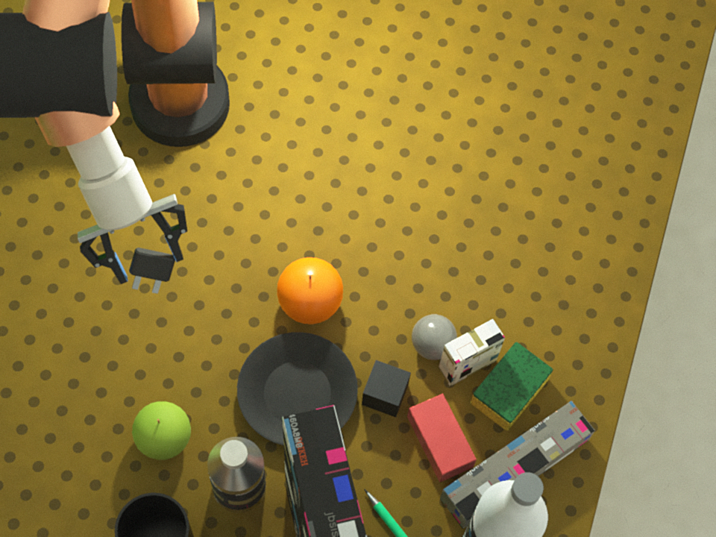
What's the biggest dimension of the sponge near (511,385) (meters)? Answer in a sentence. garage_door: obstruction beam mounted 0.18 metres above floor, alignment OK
The span of the sponge near (511,385) along its longest direction is 0.1 metres.
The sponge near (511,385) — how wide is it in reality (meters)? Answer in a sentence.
The width of the sponge near (511,385) is 0.06 metres.
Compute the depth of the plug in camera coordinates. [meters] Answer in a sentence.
Along the camera's viewing axis, the plug is 1.46 metres out.
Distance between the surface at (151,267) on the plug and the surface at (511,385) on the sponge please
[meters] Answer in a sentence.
In the real scene, the surface at (151,267) on the plug and the surface at (511,385) on the sponge are separated by 0.49 metres, point to point.
